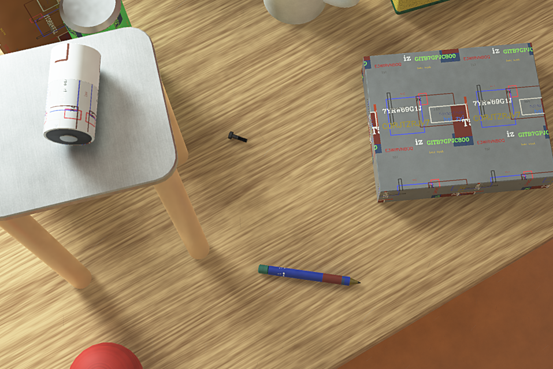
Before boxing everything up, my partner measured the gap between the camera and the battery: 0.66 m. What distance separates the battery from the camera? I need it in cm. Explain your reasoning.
Distance ~ 66.0 cm (from the question)
There's nothing to calculate: the depth is 66.0 cm.
